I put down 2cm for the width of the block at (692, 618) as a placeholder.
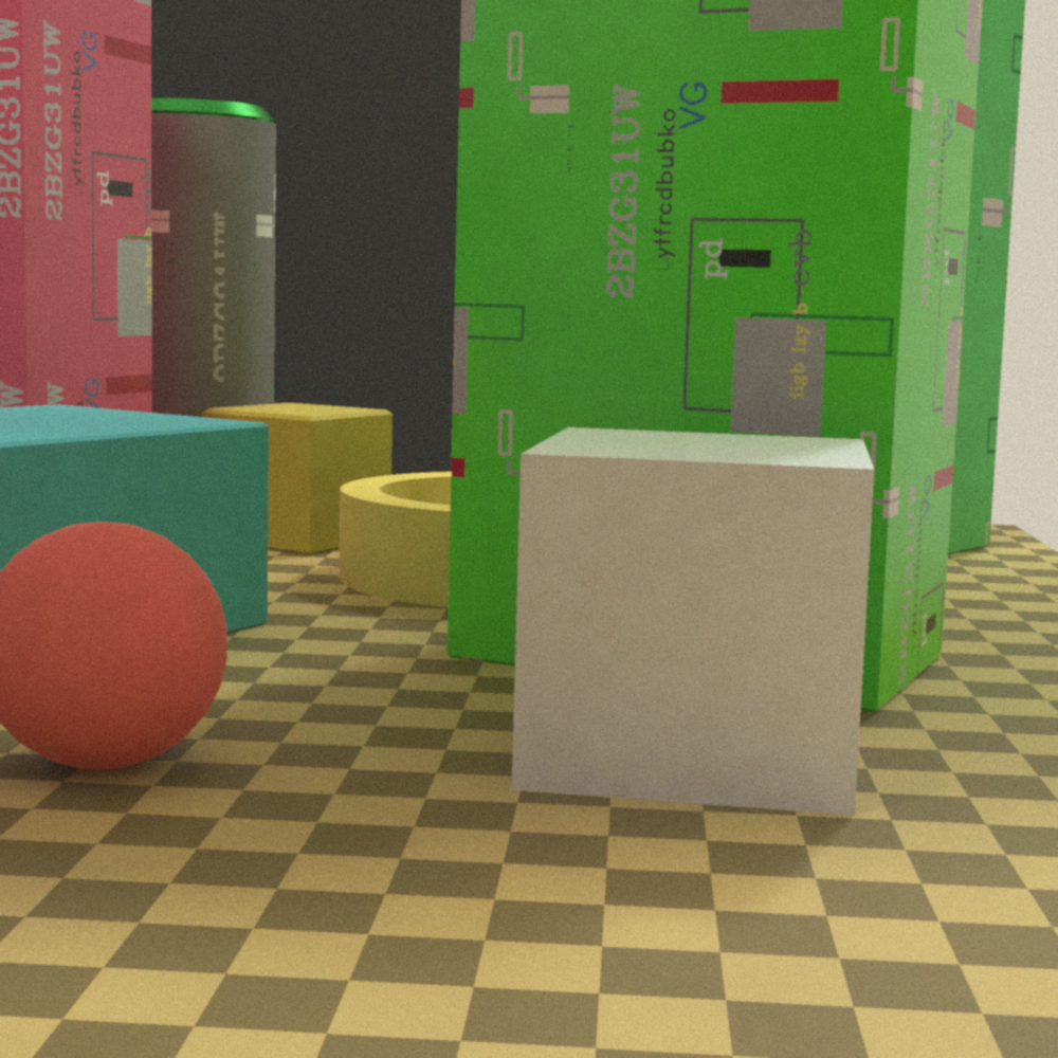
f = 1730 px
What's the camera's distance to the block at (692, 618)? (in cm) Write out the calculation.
True size: about 5.4 cm
Edge pixels: (516, 612), (865, 627)
Apparent size = sqrt((865 - 516)^2 + (627 - 612)^2) = 349 px
Depth = focal length * true size / apparent size = 1730 * 5.4 / 349 = 26.8 cm
